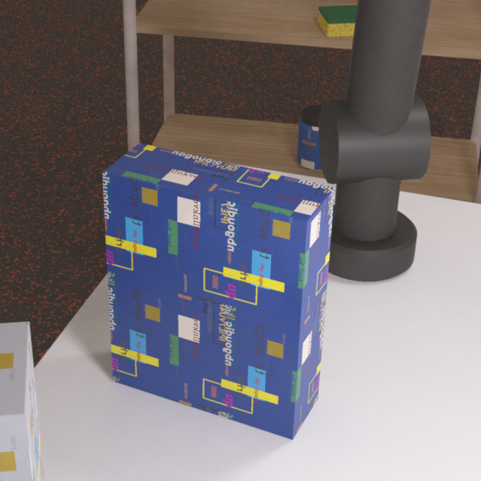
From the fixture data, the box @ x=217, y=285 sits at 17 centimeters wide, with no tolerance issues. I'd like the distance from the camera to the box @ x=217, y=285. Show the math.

Physical span = 17.0 cm (as stated)
Edge pixels: (108, 282), (325, 300)
Apparent span = √((325 - 108)² + (300 - 282)²) = 218 px
Focal length ≈ 1050 px
Distance = focal length · physical span / apparent span = 1050 · 17.0 / 218 = 81.9 cm
